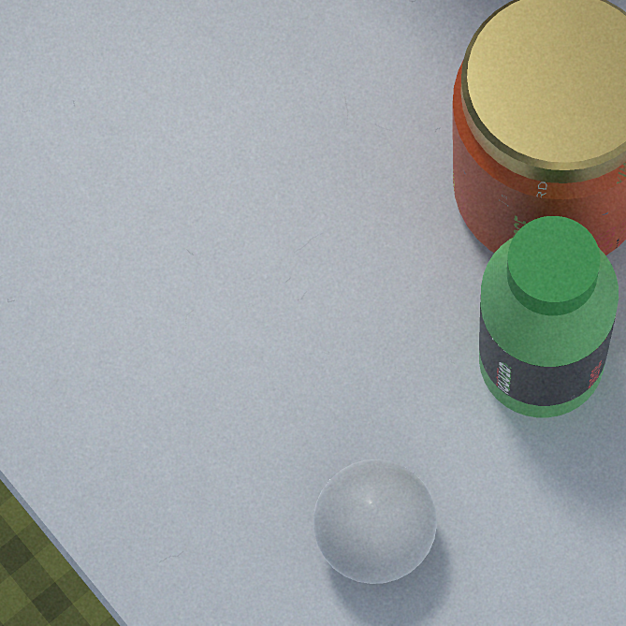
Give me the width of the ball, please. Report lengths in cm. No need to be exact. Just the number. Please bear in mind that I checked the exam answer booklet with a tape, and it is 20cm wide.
4
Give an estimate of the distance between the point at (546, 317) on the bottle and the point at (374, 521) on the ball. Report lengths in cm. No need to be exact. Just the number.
9
